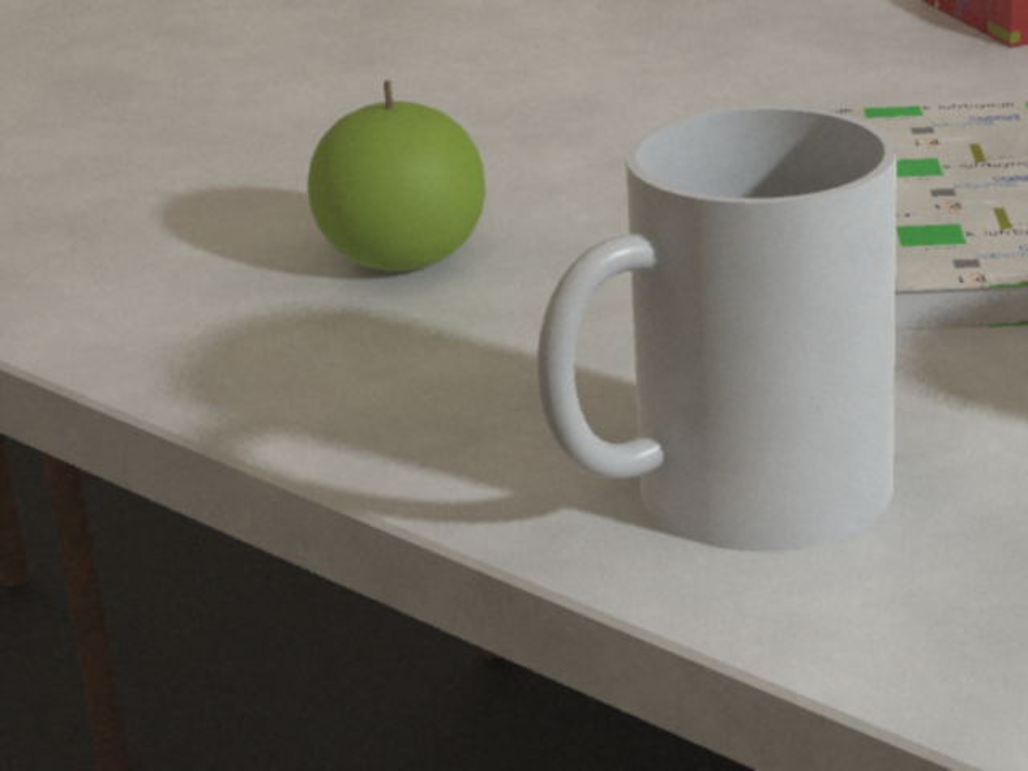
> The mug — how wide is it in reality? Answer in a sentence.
I'd put it at 3.9 inches.
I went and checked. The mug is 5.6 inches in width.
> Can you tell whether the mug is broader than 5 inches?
yes
